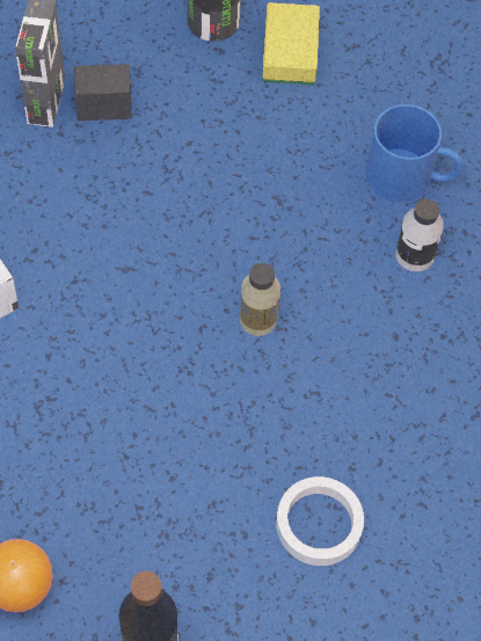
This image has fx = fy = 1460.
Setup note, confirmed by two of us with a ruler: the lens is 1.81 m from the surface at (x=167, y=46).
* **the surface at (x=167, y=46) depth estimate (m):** 1.81
